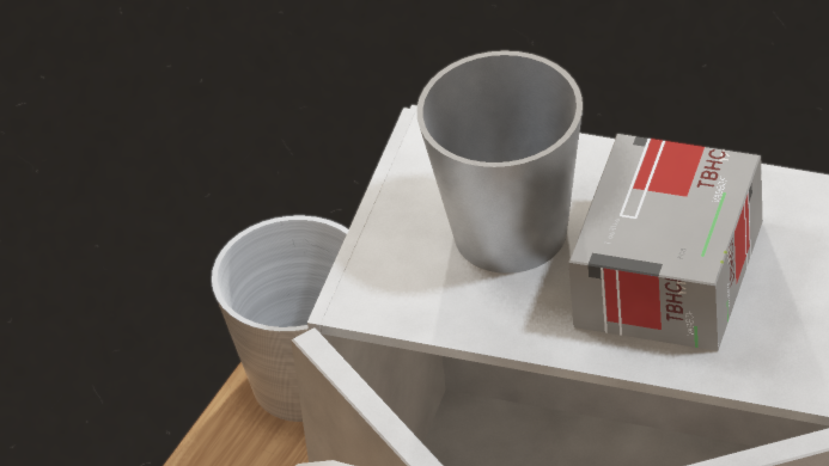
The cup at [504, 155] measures 0.07 meters across.
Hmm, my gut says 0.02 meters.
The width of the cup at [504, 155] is 0.07 meters.
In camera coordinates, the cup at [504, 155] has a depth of 2.35 meters.
